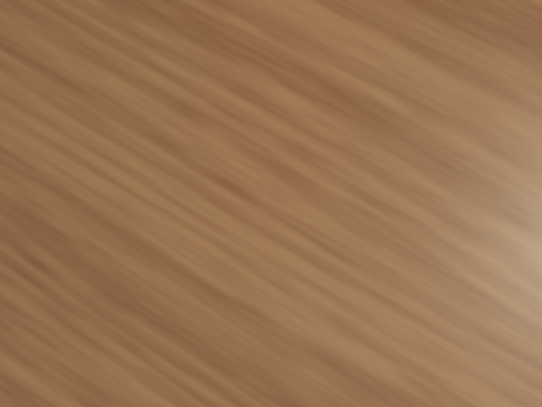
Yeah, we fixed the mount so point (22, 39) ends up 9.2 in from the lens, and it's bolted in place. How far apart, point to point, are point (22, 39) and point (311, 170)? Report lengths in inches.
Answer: I get 4.1 in.
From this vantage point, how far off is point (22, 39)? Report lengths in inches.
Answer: 9.2 in, going by the figure you gave.
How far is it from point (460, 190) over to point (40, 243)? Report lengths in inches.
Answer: It comes to 4.9 in.
